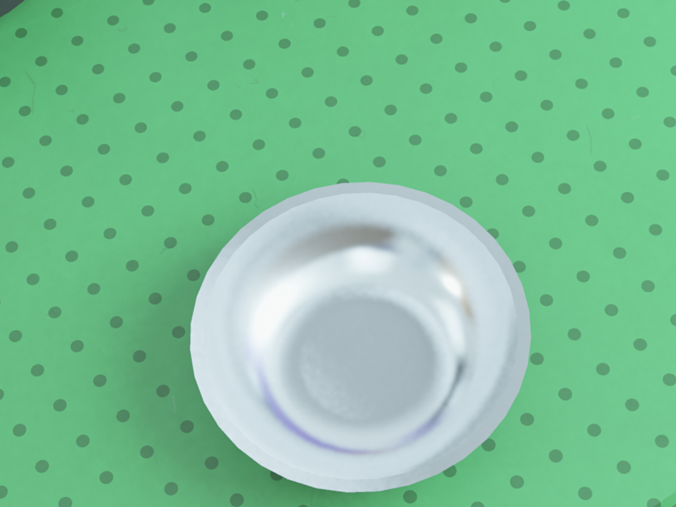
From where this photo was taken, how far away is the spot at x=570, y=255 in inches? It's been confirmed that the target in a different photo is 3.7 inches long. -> It's 17.4 inches away.
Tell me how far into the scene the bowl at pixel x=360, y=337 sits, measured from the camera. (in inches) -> It's about 16.9 inches away.
